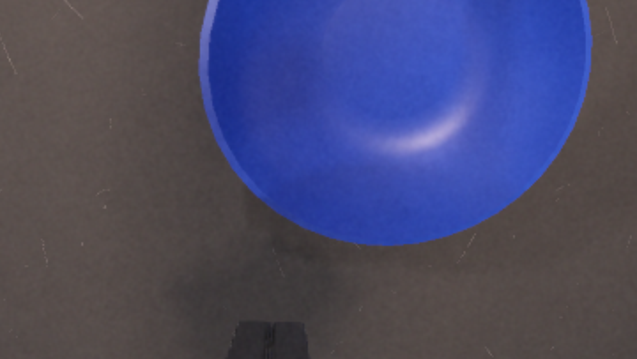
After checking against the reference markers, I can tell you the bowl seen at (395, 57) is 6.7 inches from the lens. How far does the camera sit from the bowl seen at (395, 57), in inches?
6.7
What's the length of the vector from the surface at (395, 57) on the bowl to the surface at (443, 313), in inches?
7.2
